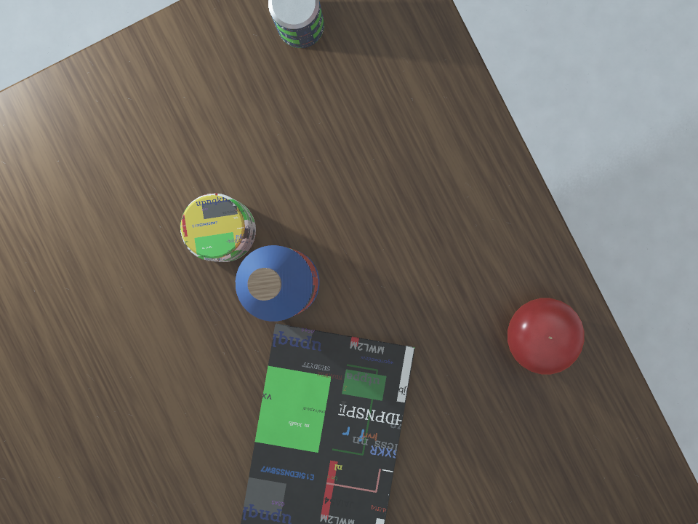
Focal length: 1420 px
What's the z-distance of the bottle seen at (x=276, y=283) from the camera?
approximately 1.3 meters

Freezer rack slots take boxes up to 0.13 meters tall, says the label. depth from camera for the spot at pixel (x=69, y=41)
approximately 2.4 meters

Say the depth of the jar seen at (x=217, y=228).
approximately 1.5 meters

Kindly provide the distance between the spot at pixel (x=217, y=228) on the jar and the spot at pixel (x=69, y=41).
approximately 1 meter

